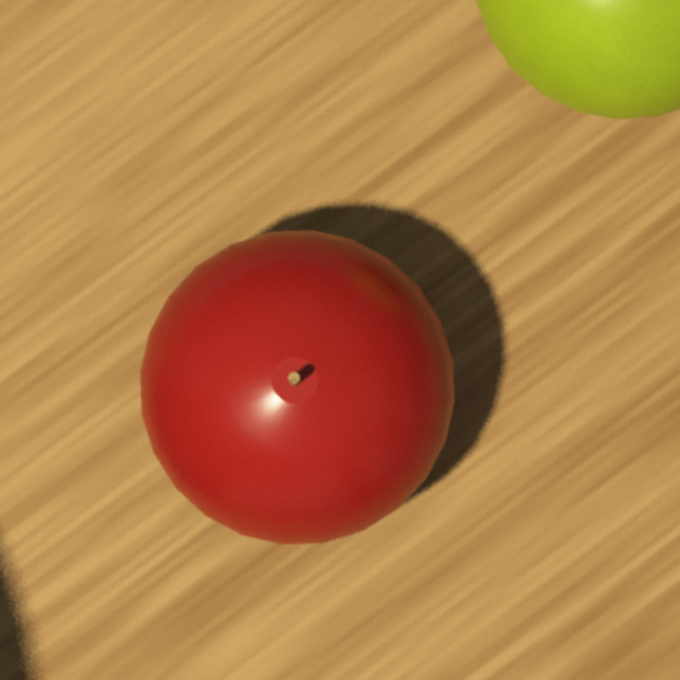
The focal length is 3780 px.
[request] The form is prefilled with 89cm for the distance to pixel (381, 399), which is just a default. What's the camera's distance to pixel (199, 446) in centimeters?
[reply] 84.7cm.
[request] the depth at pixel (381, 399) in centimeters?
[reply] 84.3cm.
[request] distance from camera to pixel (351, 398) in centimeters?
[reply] 84cm.
